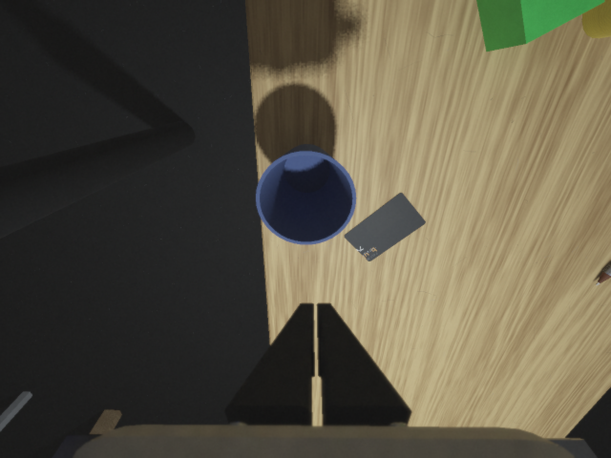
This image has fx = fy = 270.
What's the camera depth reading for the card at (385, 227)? 32.7 cm
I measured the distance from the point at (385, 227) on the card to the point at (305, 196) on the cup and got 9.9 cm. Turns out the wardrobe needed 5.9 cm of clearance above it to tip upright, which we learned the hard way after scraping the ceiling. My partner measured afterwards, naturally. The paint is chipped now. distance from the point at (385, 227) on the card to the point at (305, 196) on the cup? 9.9 cm
